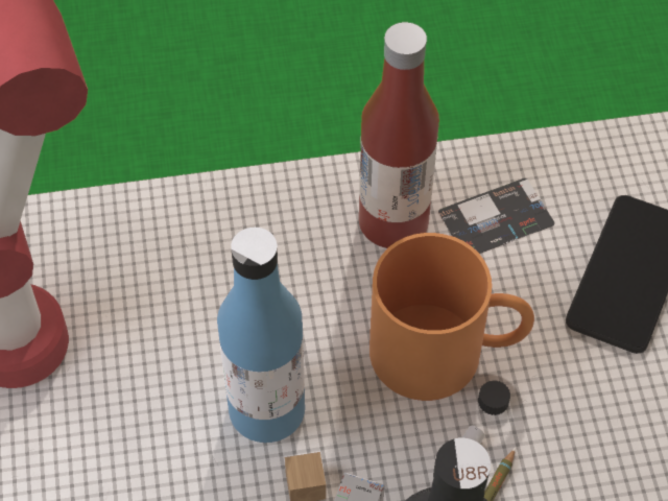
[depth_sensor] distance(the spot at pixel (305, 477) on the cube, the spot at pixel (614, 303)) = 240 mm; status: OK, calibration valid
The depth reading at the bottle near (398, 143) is 888 mm.
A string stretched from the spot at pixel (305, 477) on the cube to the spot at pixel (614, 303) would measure 240 mm.
